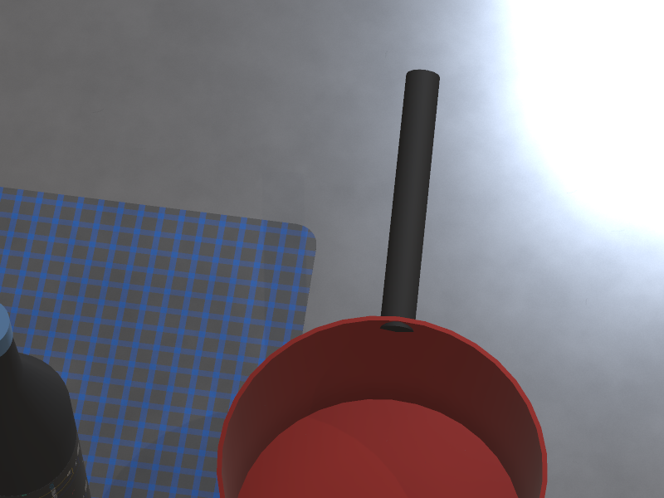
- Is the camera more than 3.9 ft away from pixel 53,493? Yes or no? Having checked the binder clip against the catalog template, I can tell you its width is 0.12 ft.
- Yes
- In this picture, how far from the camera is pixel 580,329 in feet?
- 5.5 ft, roughly.
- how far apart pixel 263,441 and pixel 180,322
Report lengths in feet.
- Looks like 0.4 ft.
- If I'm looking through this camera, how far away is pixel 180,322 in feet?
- It's roughly 5.5 ft from the lens.
